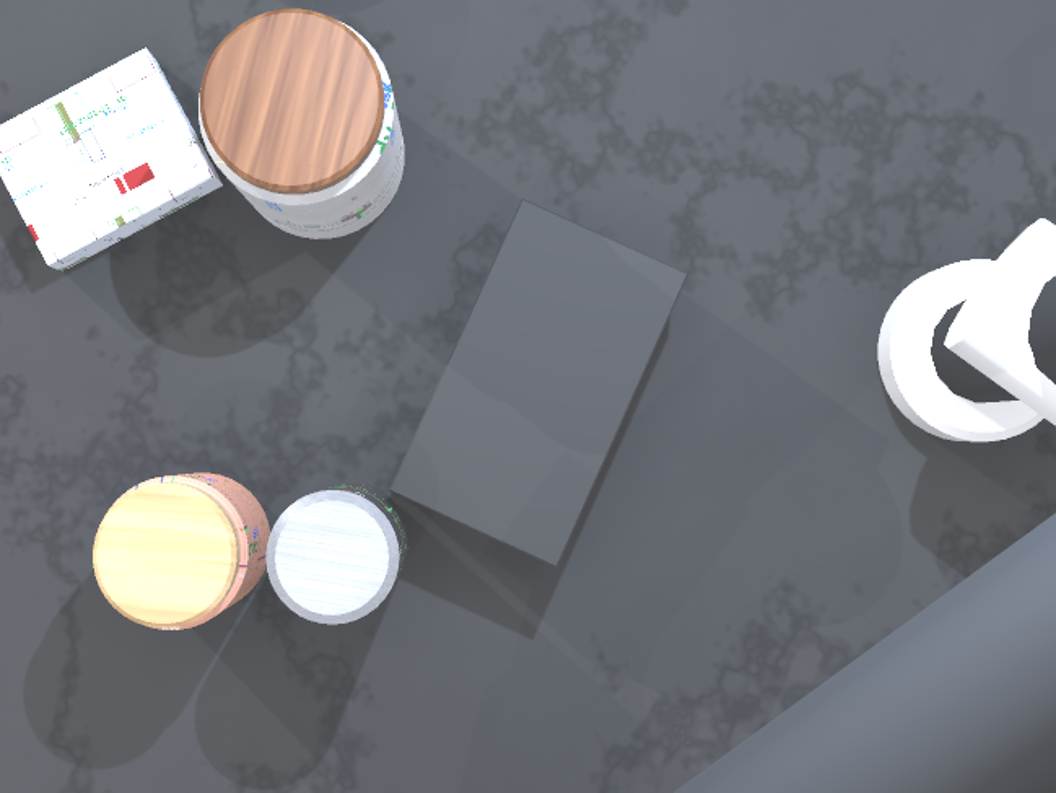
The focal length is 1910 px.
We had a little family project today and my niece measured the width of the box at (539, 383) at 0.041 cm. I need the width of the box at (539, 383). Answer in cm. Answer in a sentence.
Roughly 7.9 cm. The 0.041 cm figure must have the wrong number or unit.

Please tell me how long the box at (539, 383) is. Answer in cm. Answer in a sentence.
It's 13.8 cm long.

